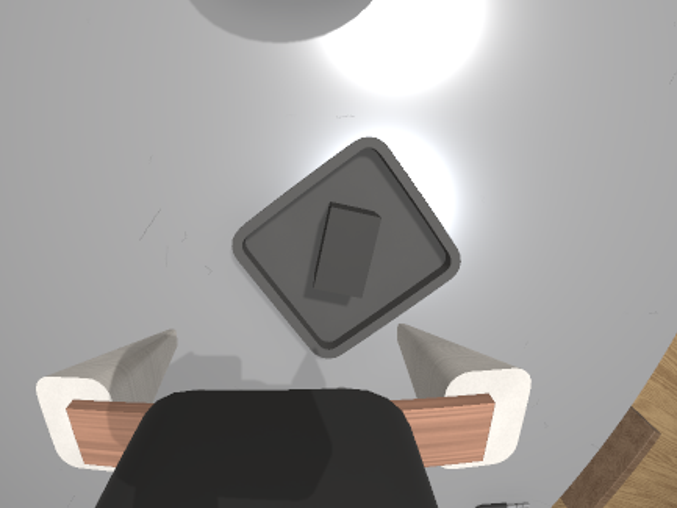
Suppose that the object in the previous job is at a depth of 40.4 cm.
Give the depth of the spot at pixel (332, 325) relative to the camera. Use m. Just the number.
0.359

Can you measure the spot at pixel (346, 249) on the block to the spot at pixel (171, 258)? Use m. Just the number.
0.147

